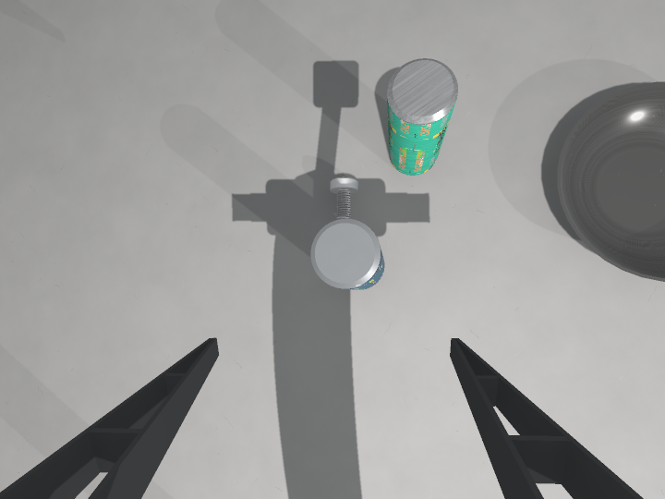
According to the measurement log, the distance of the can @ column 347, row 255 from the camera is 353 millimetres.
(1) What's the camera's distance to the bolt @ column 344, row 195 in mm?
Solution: The camera is 510 millimetres from the bolt @ column 344, row 195.
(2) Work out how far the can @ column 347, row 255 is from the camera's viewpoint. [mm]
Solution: From what you told me, 353 millimetres.
